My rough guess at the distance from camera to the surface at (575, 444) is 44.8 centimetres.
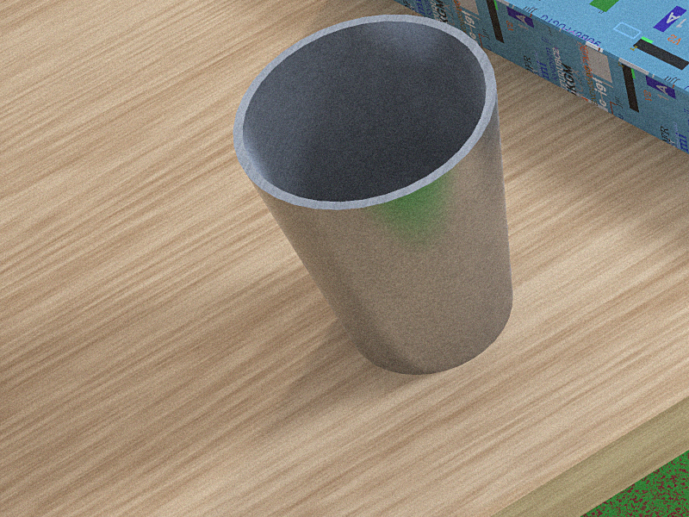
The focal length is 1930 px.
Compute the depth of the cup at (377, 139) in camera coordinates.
62 centimetres.
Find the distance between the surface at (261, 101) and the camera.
58.6 centimetres.
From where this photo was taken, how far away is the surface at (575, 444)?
58.6 centimetres.
